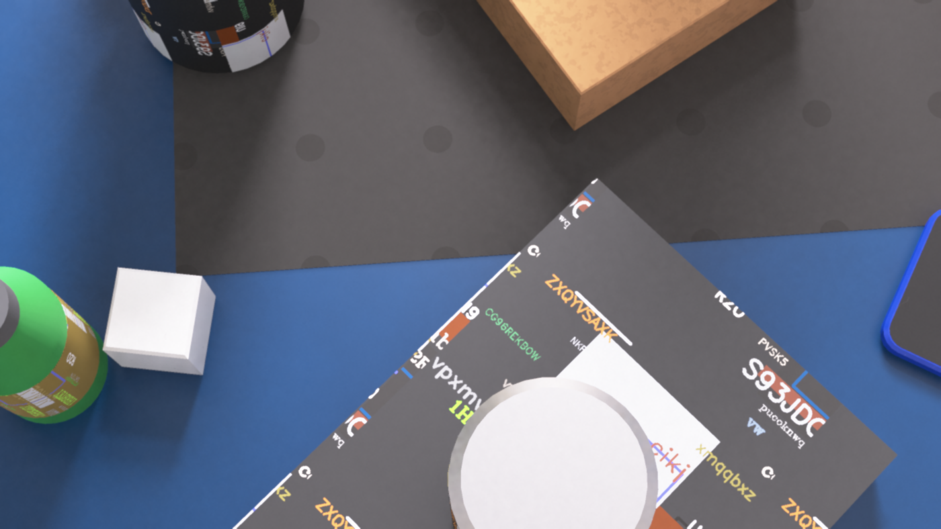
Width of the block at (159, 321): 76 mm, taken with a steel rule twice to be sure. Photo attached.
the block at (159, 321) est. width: 76 mm
